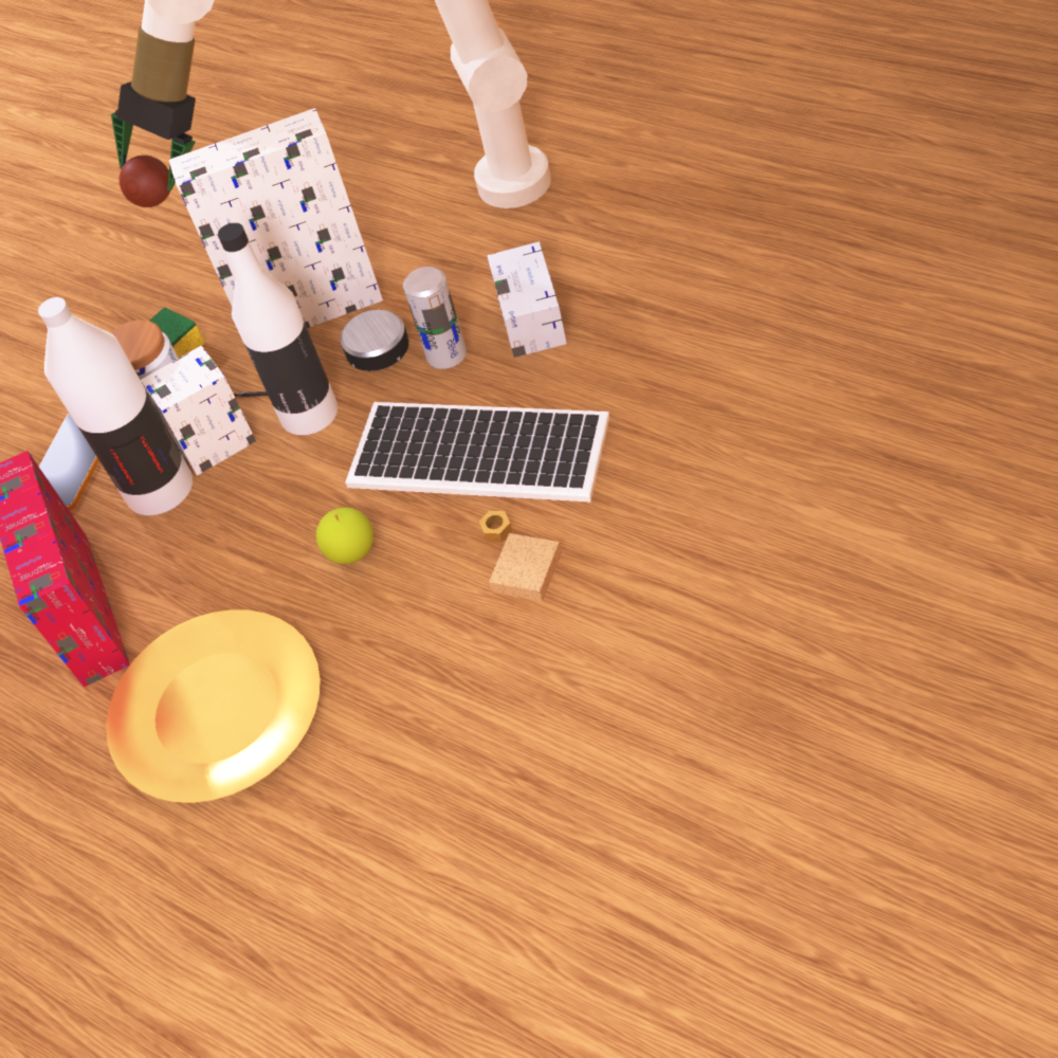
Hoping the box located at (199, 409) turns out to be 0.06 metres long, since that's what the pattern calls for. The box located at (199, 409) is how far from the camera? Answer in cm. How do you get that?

True size ≈ 13.5 cm
Opposite edges: (173, 362), (226, 457)
Size in pixels = √((226 - 173)² + (457 - 362)²) = 109 px
Focal length ≈ 1420 px
Distance = focal length × true size / size in pixels = 1420 × 13.5 / 109 = 175.9 cm
